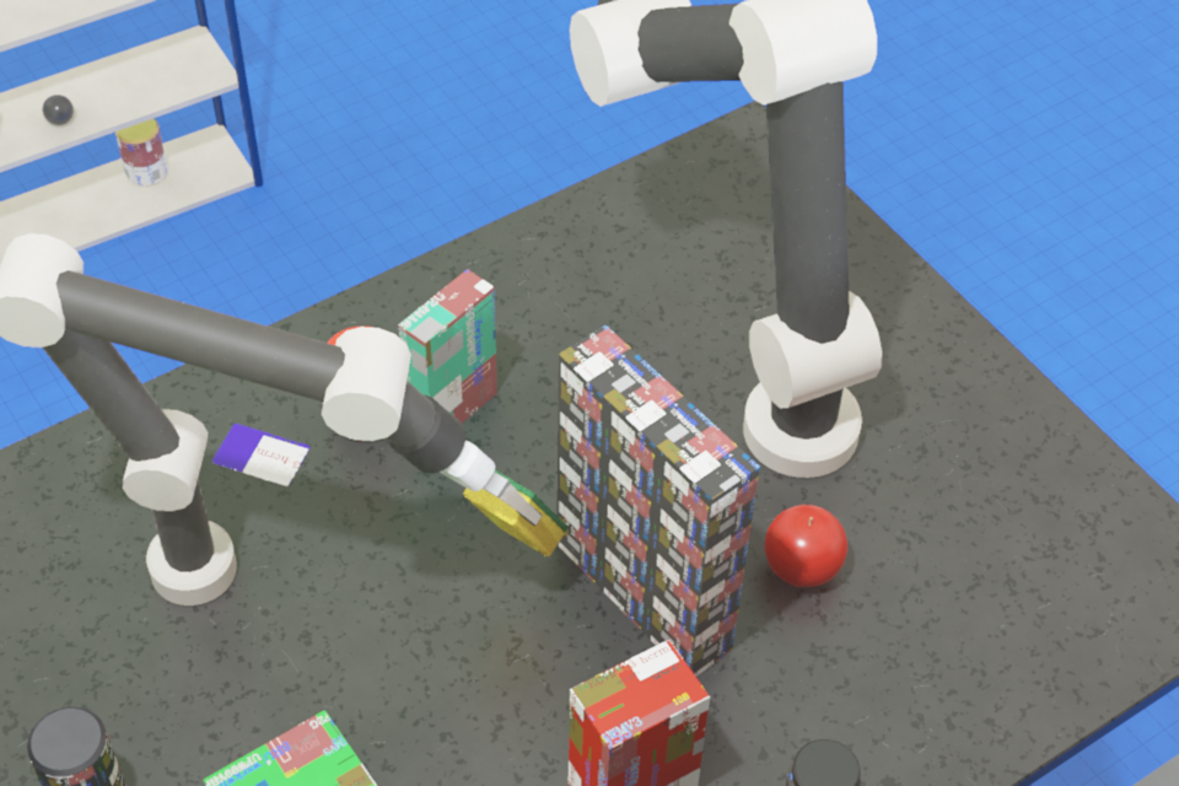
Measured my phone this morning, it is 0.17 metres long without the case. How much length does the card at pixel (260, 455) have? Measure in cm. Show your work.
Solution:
Distance ≈ 196.4 cm
Endpoints: (224, 443), (298, 466)
Span in the image = √((298 − 224)² + (466 − 443)²) = 77 px
Focal length ≈ 1920 px
Actual span = distance × span in the image ÷ focal length = 196.4 × 77 ÷ 1920 = 7.9 cm
